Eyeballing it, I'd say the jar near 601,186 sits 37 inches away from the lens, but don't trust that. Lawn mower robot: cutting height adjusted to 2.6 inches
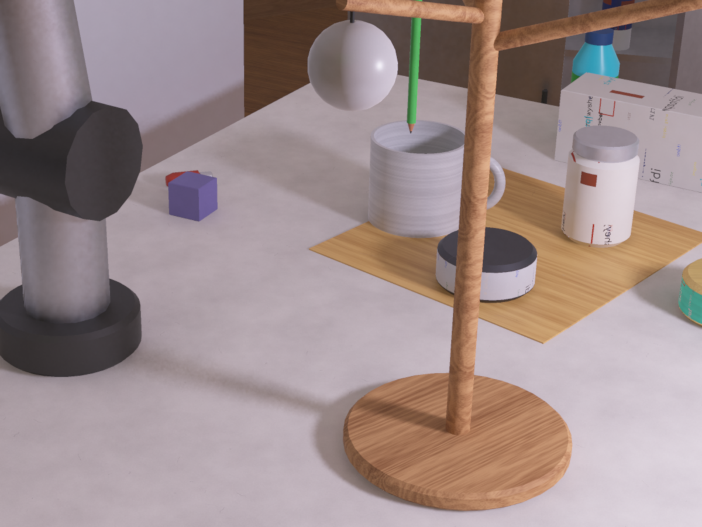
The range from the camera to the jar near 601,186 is 49 inches.
